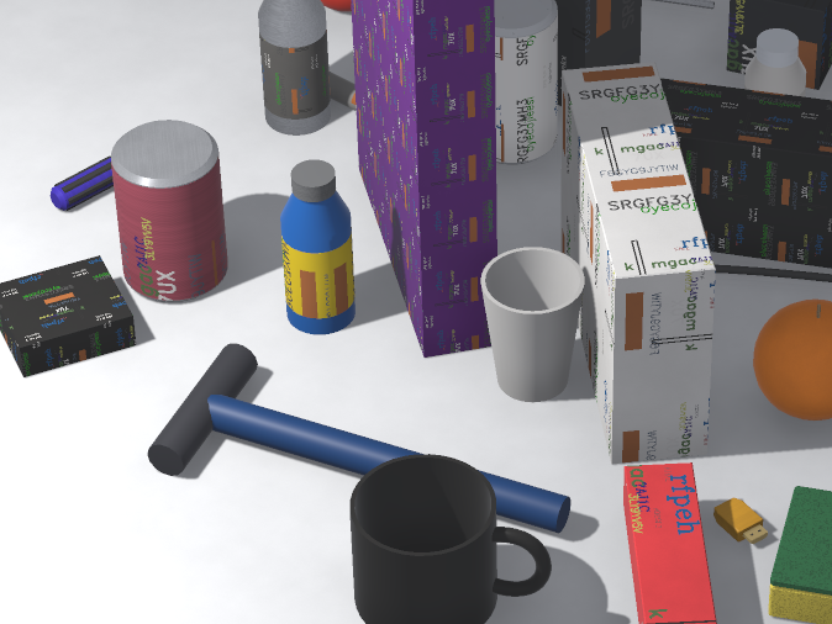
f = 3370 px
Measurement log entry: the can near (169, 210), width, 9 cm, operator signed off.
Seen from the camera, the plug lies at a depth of 272 cm.
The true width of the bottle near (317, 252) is 6 cm.
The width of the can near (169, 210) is 9 cm.
